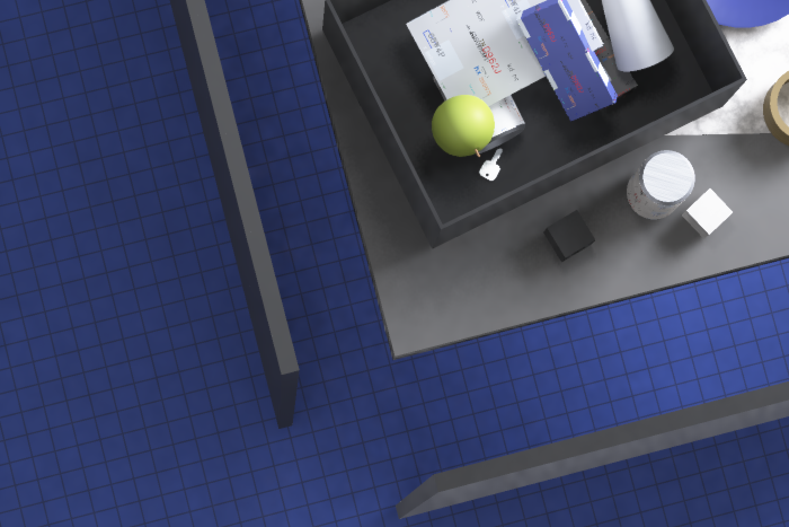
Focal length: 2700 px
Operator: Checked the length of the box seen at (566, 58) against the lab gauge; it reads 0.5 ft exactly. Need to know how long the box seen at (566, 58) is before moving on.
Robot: 0.5 ft
